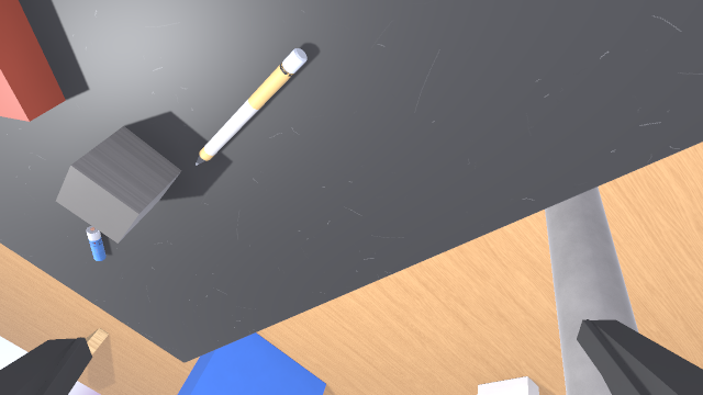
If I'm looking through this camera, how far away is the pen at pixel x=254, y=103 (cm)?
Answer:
It's about 24.3 cm away.
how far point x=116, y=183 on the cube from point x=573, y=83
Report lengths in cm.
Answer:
27.5 cm
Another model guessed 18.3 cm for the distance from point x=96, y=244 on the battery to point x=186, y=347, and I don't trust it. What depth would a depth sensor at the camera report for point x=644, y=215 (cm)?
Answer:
It's about 121.2 cm away.
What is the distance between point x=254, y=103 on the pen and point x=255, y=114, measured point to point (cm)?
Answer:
Estimated: 1.6 cm.
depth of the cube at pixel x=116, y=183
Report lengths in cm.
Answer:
Depth: 27.4 cm.
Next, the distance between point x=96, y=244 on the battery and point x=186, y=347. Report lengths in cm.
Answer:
I get 18.9 cm.
